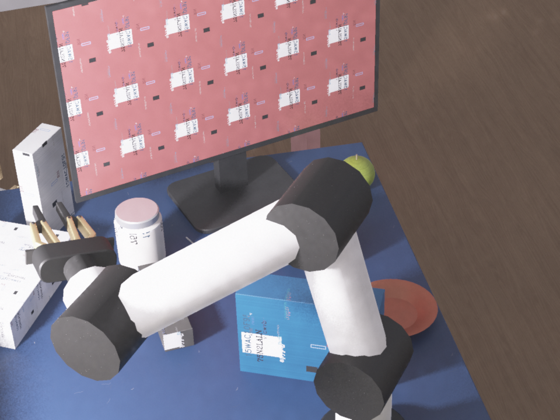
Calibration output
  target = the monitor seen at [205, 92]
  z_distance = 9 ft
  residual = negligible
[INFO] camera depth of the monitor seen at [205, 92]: 9 ft
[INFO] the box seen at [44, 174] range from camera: 9 ft
